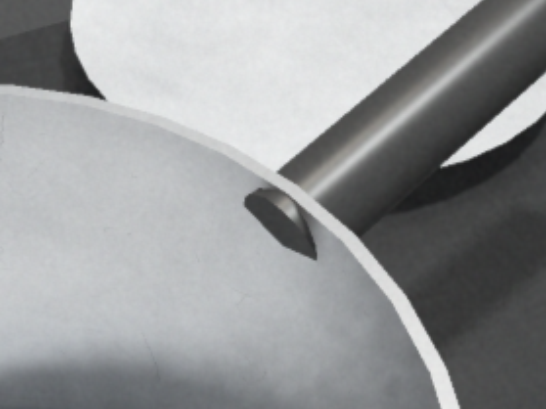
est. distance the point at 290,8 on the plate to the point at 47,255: 21 cm.
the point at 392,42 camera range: 45.8 cm.
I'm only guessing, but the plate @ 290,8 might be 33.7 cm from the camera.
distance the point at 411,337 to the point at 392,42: 26 cm.
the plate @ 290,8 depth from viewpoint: 47.2 cm.
